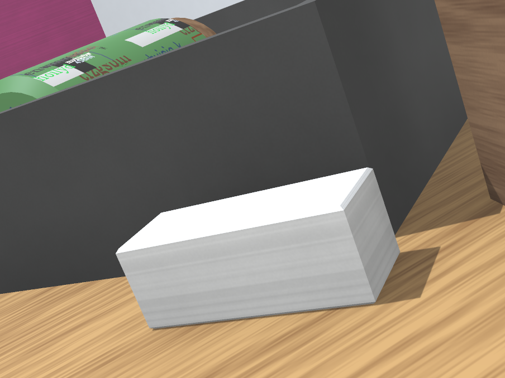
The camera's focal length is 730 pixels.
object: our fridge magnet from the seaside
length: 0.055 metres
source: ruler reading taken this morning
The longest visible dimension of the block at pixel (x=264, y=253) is 0.08 metres.
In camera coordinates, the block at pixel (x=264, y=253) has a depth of 0.2 metres.
